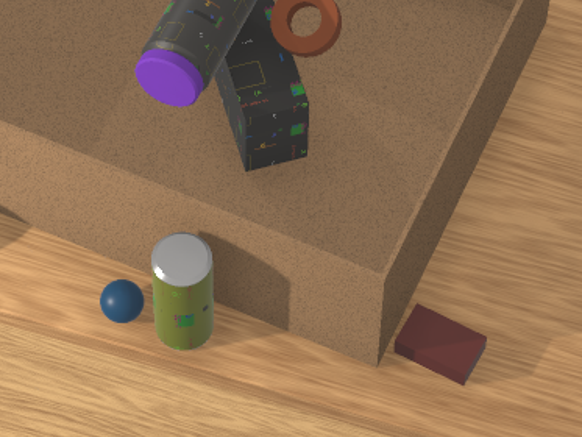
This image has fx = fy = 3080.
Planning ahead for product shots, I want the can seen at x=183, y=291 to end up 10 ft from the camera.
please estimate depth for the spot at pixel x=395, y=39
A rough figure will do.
roughly 10 ft

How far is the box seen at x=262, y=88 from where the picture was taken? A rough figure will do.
roughly 9 ft

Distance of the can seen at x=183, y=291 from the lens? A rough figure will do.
roughly 9 ft

